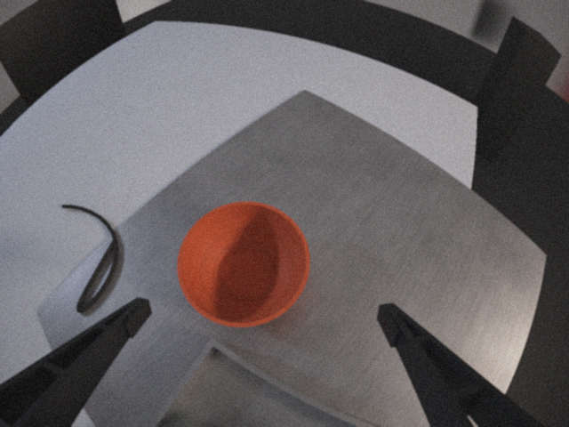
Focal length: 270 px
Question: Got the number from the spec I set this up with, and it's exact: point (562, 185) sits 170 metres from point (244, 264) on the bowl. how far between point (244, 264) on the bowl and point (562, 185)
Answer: 170 metres can't be right. It looks like about 2.489 metres.

